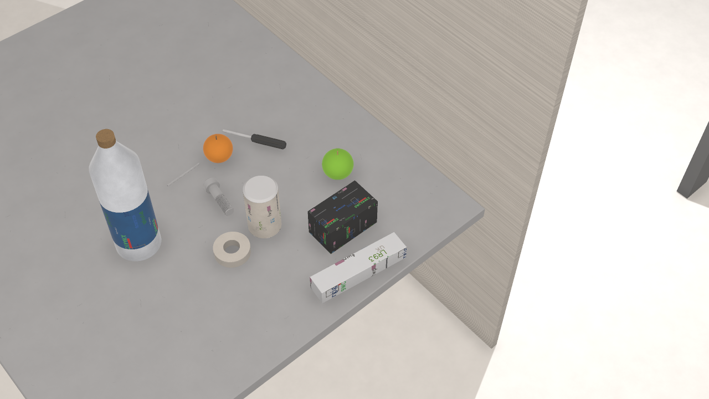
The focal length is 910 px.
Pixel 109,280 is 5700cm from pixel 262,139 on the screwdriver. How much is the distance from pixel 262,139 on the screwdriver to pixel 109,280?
5700cm can't be right. It looks like about 43cm.
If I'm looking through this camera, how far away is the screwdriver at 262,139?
~191cm.
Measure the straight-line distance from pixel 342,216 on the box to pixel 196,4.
~78cm.
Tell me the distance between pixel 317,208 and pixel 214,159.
~27cm.
